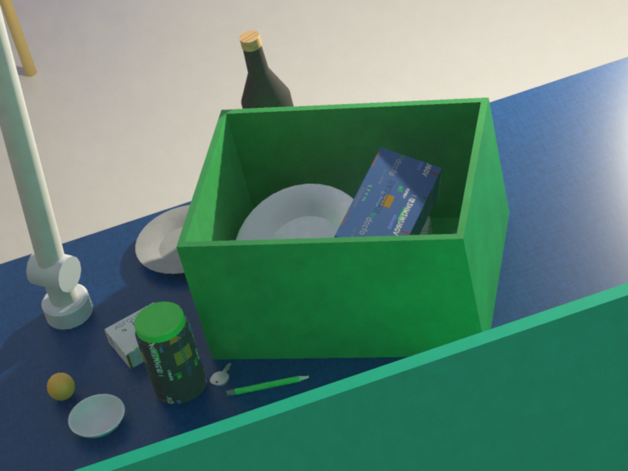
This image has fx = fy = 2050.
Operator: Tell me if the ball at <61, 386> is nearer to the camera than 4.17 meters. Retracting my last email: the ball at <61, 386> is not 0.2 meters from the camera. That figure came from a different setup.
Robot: yes
